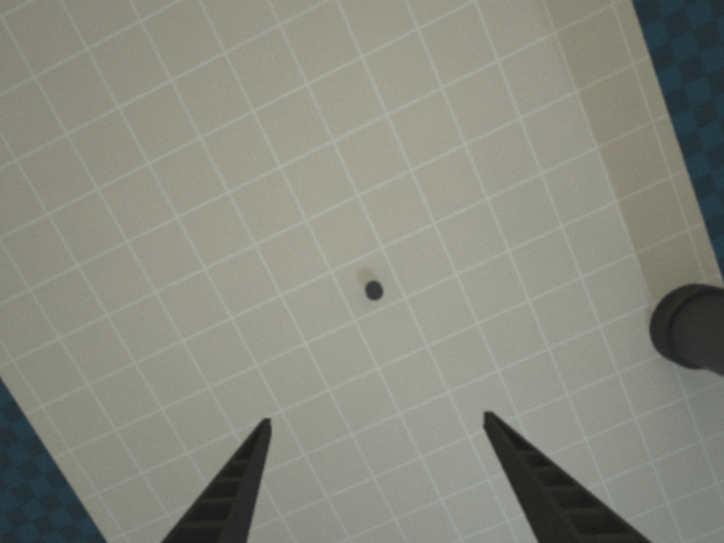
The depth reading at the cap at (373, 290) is 40.9 cm.
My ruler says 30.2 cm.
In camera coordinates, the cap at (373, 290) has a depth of 30.2 cm.
